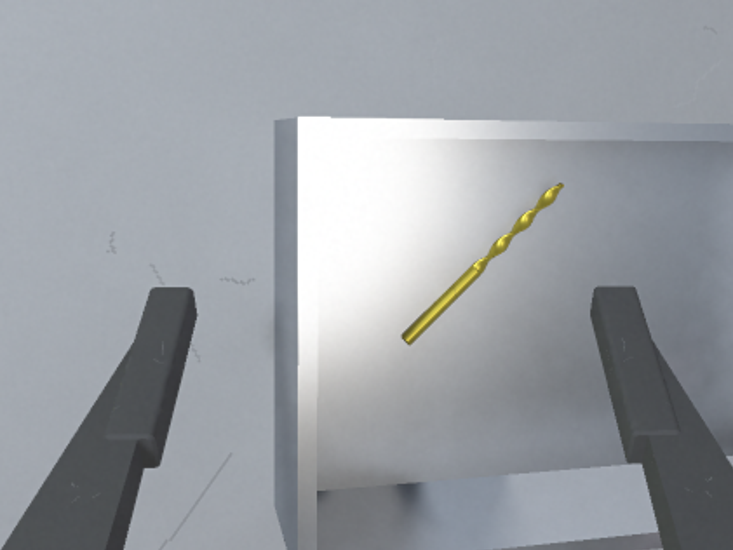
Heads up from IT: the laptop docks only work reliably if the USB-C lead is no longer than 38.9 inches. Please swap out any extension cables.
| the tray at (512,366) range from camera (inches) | 9.1 |
